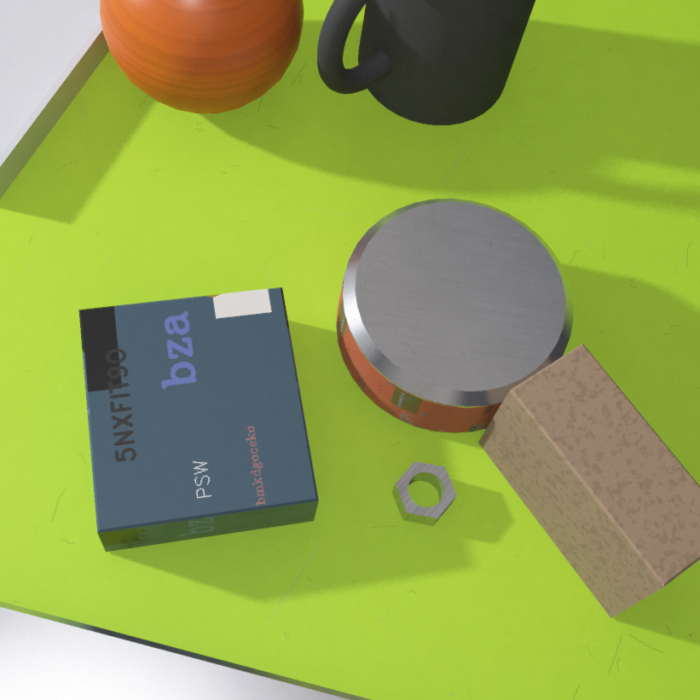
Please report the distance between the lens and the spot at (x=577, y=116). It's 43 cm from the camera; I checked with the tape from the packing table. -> 43 cm
